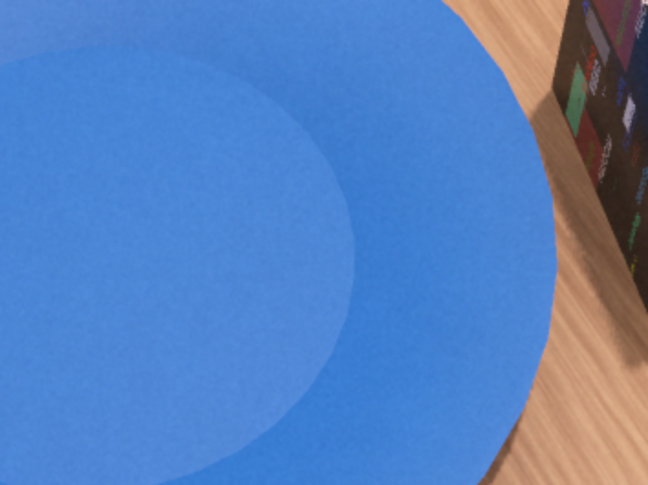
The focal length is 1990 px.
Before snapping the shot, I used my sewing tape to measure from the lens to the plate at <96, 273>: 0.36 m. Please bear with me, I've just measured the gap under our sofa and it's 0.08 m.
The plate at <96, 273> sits 0.36 m from the camera.
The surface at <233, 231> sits 0.37 m from the camera.
